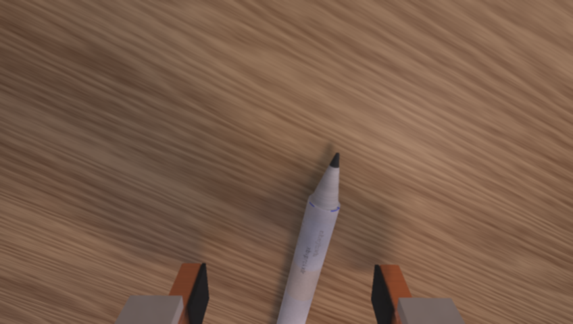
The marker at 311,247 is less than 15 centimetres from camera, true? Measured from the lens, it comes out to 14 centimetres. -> Yes.
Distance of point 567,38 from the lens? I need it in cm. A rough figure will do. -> That's 12 centimetres.
